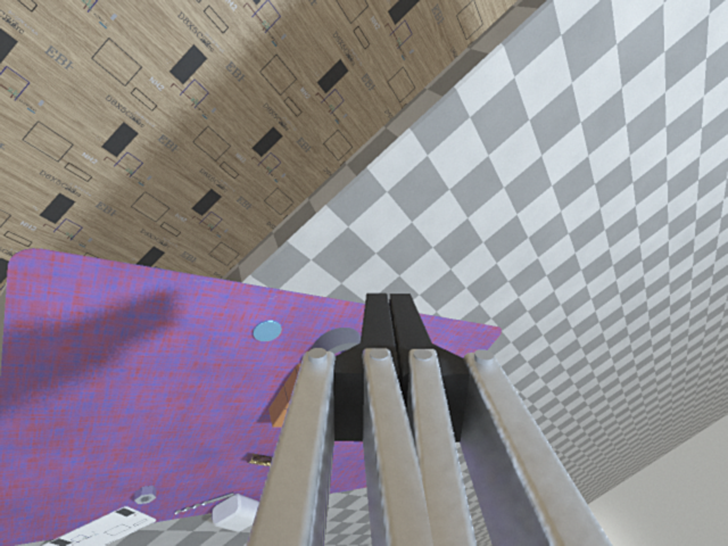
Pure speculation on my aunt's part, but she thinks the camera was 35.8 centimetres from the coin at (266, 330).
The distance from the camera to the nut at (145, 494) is 35.6 centimetres.
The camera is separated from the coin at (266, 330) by 29.3 centimetres.
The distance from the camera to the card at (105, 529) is 38 centimetres.
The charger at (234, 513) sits 41.6 centimetres from the camera.
